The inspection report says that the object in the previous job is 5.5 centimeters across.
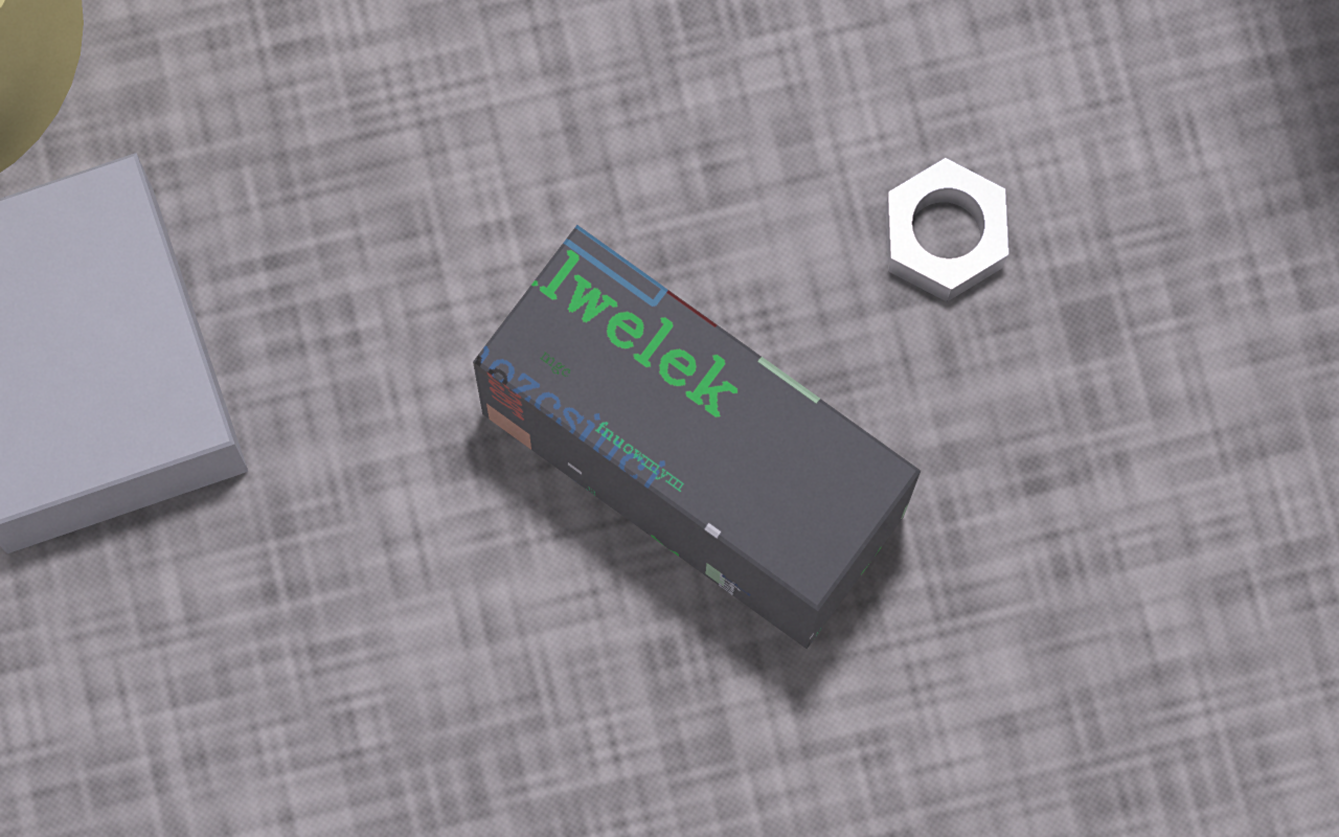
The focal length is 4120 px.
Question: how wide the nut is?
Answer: Approximately 2.9 centimeters.

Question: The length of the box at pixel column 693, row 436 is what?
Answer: It comes to about 9.3 centimeters.

